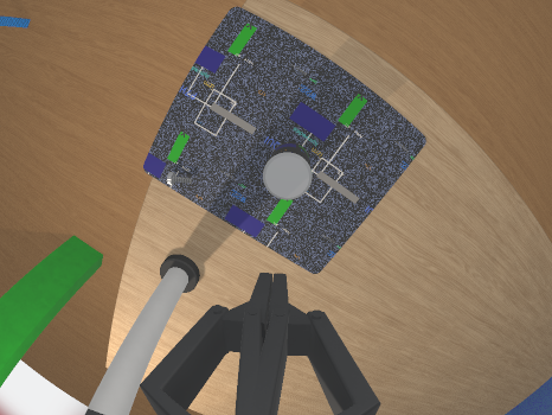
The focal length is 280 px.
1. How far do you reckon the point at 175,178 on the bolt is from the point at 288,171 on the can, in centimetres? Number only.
23.7
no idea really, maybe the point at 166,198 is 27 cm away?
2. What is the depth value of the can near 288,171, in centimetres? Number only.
36.8
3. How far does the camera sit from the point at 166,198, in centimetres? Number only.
53
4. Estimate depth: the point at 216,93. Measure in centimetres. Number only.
45.2
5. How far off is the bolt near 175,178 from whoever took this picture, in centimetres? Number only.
49.4
